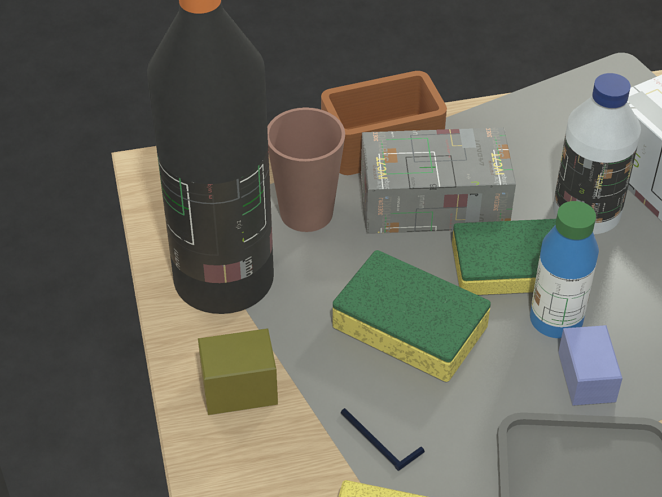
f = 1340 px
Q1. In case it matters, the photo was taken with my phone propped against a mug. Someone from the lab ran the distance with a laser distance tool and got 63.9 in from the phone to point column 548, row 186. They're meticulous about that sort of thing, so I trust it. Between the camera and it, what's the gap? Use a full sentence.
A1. Point column 548, row 186 sits 63.9 in from the camera.

